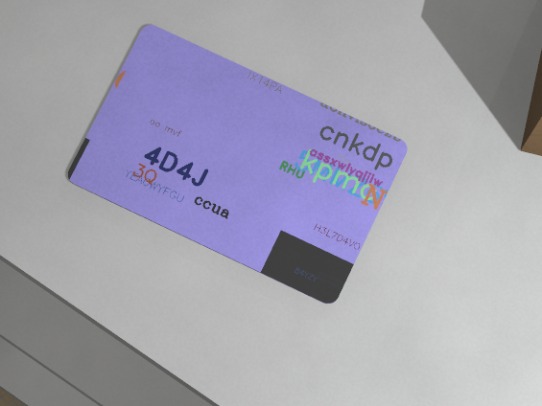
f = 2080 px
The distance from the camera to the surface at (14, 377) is 91 cm.
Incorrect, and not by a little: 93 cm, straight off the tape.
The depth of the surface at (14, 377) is 93 cm.
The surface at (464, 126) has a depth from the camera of 63 cm.
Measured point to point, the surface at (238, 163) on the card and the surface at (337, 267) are 4 cm apart.
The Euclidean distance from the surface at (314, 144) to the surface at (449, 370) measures 8 cm.
